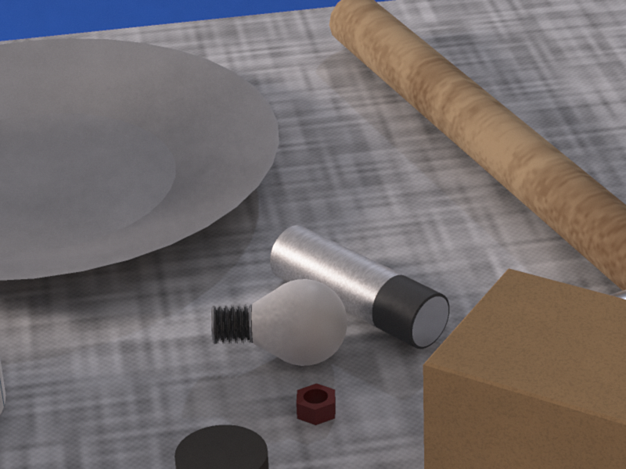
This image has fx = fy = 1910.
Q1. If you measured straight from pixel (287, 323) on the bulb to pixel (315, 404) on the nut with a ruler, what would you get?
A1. 3.1 cm.

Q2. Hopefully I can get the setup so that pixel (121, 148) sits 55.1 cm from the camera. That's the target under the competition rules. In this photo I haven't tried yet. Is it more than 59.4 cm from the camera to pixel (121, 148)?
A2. Yes.

